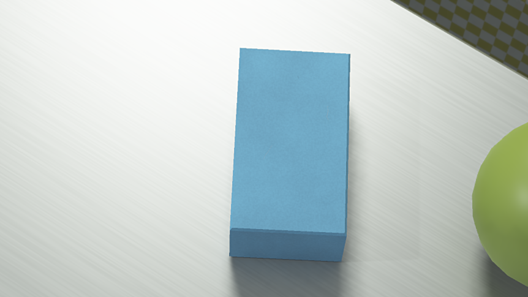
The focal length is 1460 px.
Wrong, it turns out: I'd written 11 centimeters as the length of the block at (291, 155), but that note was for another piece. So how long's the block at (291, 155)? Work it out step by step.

Distance from the camera ≈ 58.7 cm
Edges: (286, 258), (296, 51)
Apparent size = √((296 - 286)² + (258 - 51)²) = 207 px
Actual size = distance from the camera × apparent size / focal length = 58.7 × 207 / 1460 = 8.3 cm
